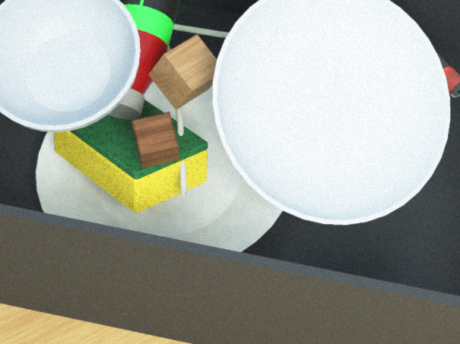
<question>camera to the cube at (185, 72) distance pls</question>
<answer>86 cm</answer>
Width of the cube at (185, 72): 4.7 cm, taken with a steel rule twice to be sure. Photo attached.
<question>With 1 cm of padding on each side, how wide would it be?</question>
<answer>6.7 cm</answer>
